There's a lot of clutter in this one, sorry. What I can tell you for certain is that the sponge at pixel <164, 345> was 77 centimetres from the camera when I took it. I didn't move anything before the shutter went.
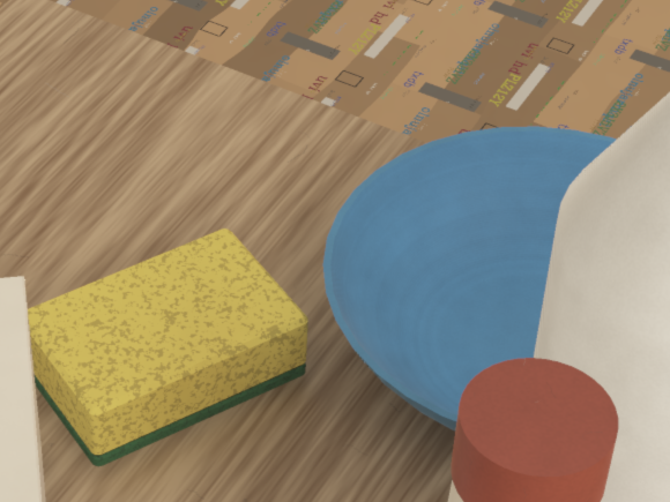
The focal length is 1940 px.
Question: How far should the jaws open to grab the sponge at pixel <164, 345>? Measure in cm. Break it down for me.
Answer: Depth ~ 77.0 cm (from the question)
Edge pixels: (132, 265), (202, 420)
Apparent size = sqrt((202 - 132)**2 + (420 - 265)**2) = 170 px
Real size = depth * apparent size / focal length = 77.0 * 170 / 1940 = 6.7 cm
